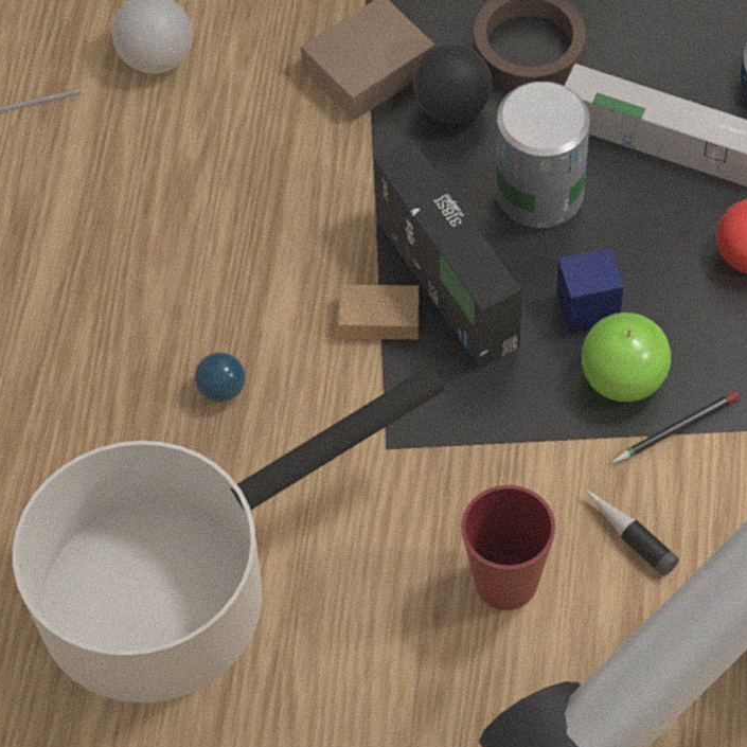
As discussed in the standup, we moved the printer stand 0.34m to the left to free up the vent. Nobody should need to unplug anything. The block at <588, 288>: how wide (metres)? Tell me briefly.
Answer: roughly 0.05m
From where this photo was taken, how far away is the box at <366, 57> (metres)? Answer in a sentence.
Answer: It's 1.89m away.
